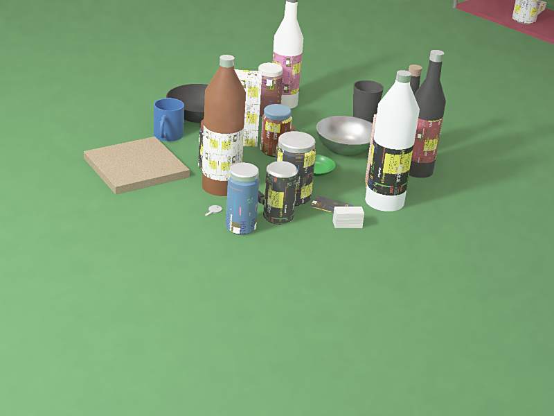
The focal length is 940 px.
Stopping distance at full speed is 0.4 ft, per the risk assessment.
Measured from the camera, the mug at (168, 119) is 7.4 ft away.
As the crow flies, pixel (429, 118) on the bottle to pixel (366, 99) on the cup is 0.9 ft.
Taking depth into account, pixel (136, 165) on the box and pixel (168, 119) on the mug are 0.6 ft apart.
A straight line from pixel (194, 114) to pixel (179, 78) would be 1.1 ft long.
